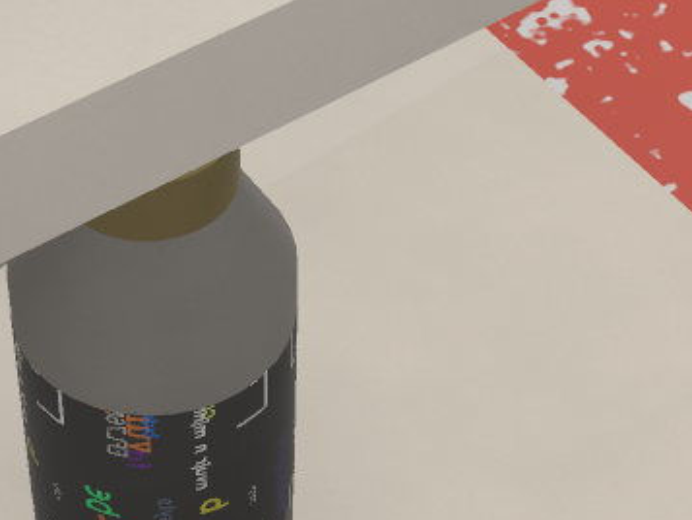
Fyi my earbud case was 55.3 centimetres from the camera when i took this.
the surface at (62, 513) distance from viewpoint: 42.2 centimetres
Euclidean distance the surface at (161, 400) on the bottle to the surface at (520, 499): 10.2 centimetres
